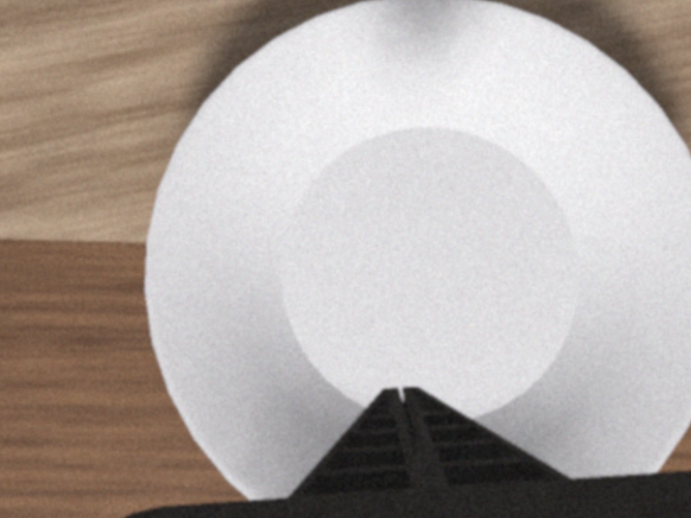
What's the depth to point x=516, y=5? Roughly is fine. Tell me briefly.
I'd say 9 inches.
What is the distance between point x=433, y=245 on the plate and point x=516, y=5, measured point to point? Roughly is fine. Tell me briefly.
The distance is about 4 inches.
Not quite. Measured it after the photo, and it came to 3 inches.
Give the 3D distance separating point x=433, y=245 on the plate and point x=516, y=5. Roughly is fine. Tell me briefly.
3 inches
